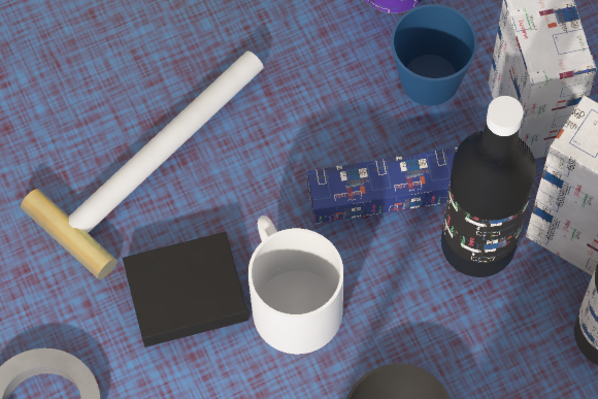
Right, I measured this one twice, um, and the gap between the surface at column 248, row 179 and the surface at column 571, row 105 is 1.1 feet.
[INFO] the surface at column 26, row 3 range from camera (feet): 6.2
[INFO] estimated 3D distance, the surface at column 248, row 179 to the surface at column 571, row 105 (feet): 1.1
